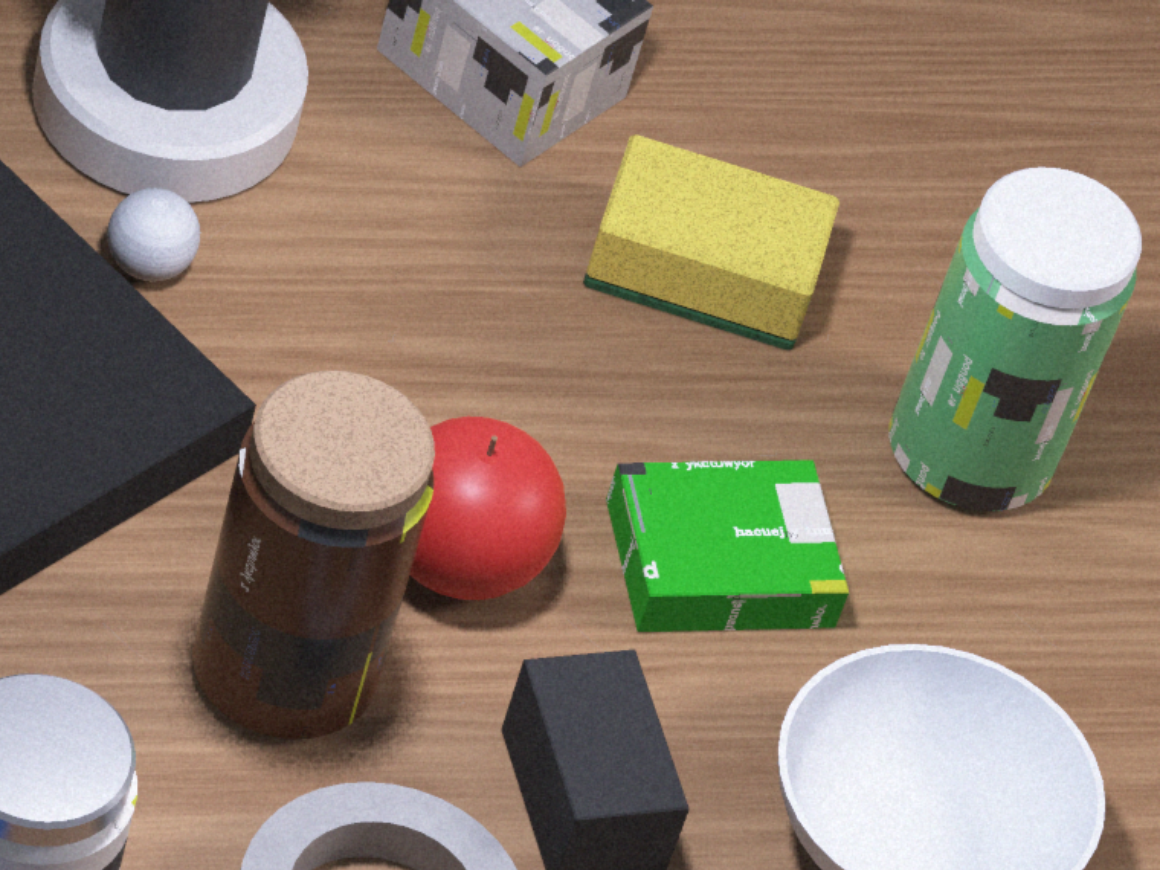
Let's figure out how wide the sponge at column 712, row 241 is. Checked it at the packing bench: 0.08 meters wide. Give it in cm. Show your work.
True size: about 8.0 cm (as stated)
Answer: 8.0 cm
